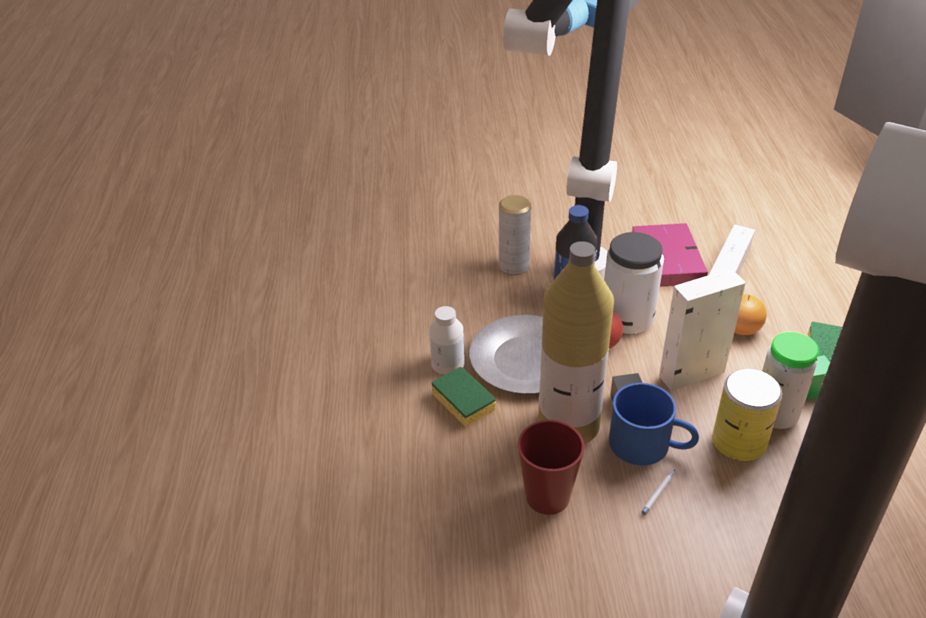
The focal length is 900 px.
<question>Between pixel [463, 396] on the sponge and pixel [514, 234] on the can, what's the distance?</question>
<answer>approx. 32 centimetres</answer>
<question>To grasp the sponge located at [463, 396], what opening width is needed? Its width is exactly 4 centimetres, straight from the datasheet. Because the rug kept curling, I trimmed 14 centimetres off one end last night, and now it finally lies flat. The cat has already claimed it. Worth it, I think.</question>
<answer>4 centimetres</answer>
